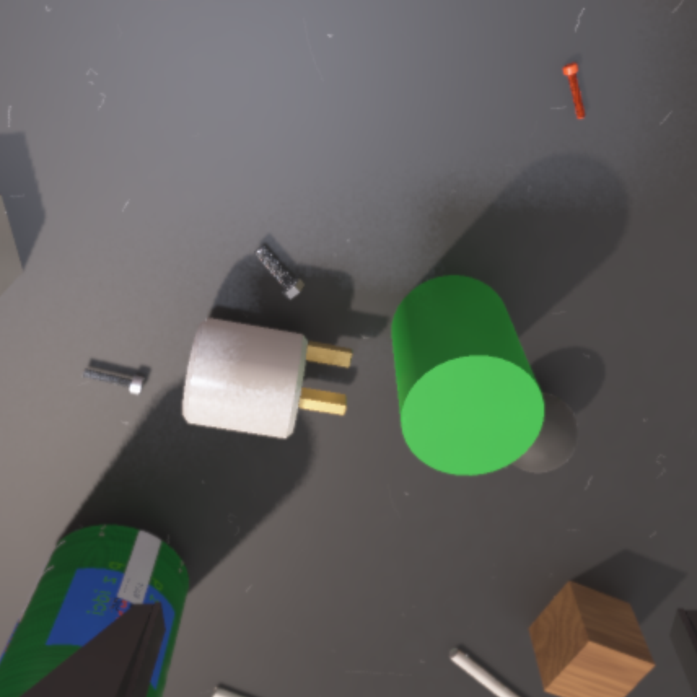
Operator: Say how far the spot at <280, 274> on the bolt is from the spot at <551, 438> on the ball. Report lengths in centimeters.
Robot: About 12.1 centimeters, straight-line.
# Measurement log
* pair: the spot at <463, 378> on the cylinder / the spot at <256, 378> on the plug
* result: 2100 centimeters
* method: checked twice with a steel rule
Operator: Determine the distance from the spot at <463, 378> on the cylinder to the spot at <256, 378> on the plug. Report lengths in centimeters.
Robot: That 2100 centimeters doesn't fit this picture. I'd estimate 7.6 centimeters.
